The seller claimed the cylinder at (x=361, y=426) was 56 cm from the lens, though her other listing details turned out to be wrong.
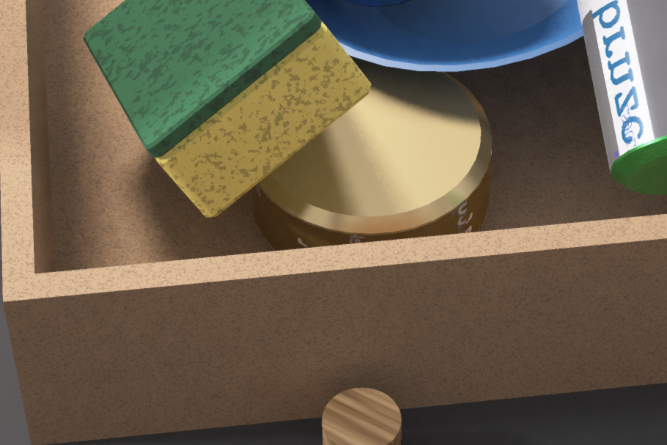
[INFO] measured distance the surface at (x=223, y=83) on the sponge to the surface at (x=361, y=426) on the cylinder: 11.6 cm
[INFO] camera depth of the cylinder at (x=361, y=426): 70.8 cm
